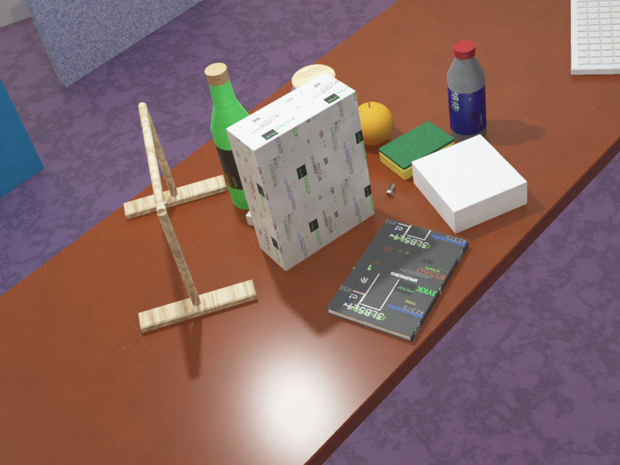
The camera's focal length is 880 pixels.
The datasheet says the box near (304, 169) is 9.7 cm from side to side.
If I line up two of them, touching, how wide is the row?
Going by the figure you gave, it's 19.4 cm.

